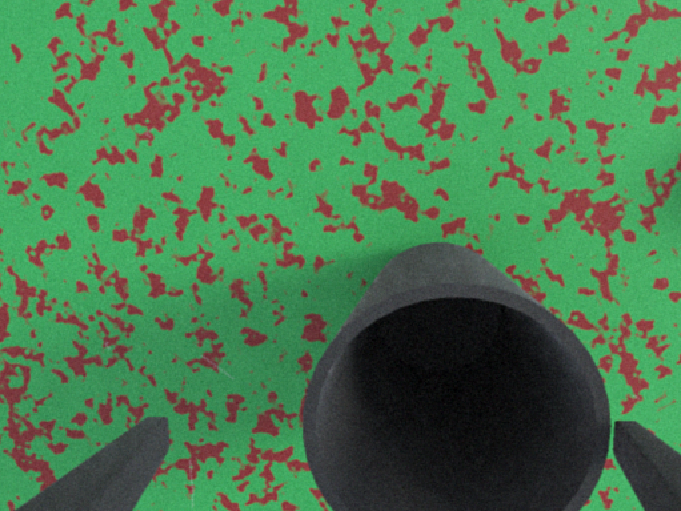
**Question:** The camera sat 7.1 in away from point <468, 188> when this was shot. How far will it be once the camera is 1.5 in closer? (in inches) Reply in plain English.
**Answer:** That comes to 5.6 in.

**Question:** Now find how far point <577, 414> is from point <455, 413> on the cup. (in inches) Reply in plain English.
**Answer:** It comes to 1.7 in.

